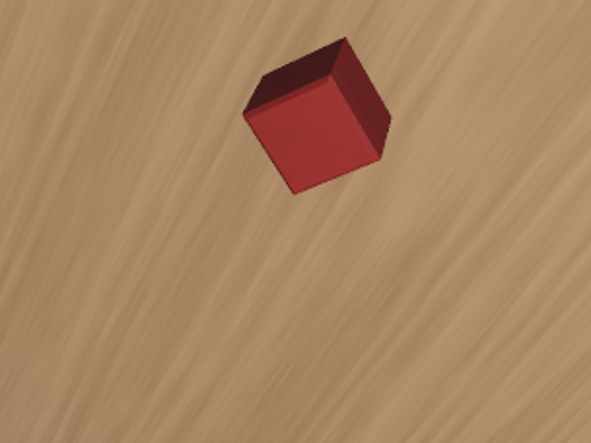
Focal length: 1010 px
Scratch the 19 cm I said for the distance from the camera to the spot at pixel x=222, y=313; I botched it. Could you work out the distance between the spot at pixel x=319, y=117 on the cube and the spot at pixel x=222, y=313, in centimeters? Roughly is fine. Close to 10 cm.
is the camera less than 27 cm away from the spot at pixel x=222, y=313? no
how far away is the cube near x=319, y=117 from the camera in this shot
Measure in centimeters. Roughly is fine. Somewhere near 26 cm.
